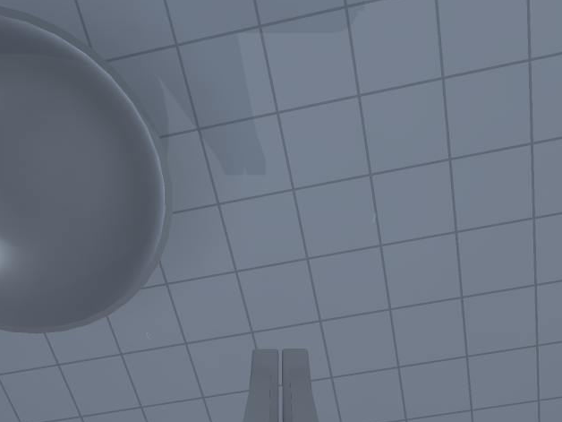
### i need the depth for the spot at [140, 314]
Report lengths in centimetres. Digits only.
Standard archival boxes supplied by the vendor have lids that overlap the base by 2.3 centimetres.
24.1

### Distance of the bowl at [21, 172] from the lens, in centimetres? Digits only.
21.2

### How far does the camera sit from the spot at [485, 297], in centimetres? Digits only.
23.5

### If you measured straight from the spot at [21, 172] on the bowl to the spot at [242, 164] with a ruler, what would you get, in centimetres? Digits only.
10.3

